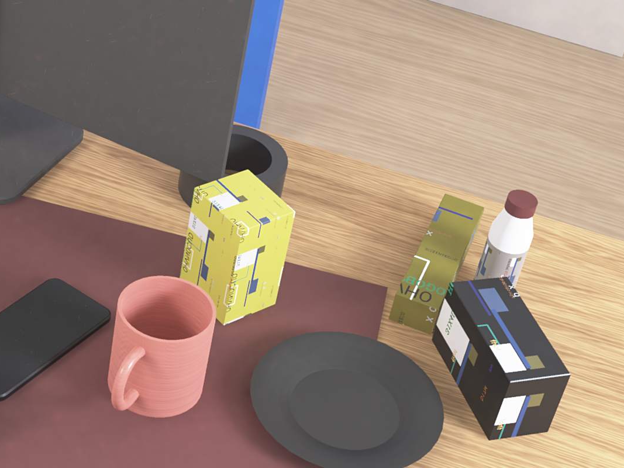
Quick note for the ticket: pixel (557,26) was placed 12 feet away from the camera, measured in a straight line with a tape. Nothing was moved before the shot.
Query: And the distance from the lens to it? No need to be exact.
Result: 12 feet
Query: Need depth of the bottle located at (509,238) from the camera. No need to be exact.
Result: 5 feet
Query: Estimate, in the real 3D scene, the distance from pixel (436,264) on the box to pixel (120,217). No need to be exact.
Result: 1 foot
